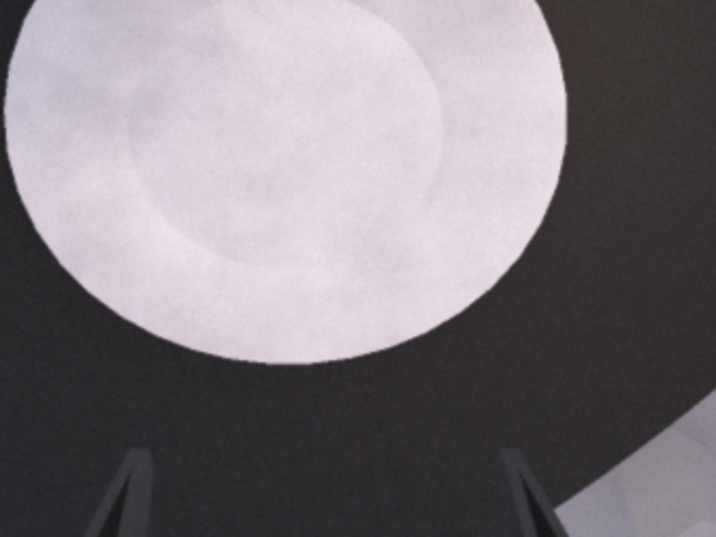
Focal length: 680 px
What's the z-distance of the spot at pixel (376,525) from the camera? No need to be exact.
Around 44 cm.
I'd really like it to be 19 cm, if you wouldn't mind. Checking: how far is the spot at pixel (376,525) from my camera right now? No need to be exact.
It's 44 cm away.
